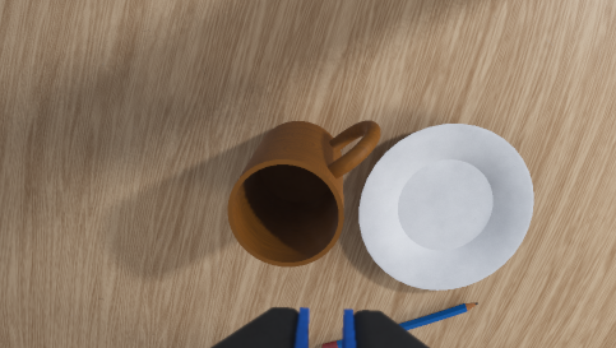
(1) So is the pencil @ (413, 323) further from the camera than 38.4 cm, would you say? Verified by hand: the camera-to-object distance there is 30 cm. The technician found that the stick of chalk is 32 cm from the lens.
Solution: Nope
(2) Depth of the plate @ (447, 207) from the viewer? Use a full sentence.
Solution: The camera is separated from the plate @ (447, 207) by 27.7 cm.
